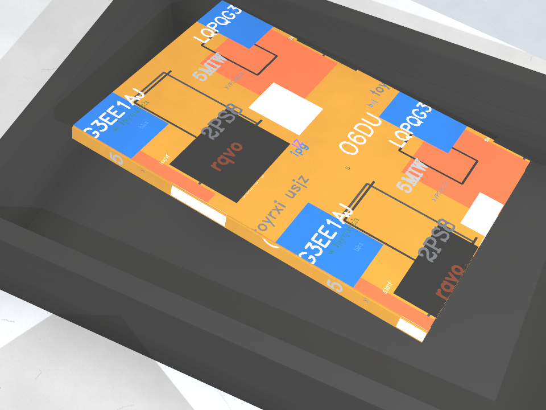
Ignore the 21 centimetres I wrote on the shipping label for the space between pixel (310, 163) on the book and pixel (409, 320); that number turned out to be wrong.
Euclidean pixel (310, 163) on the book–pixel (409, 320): 11.8 centimetres
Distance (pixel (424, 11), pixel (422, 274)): 30.2 centimetres
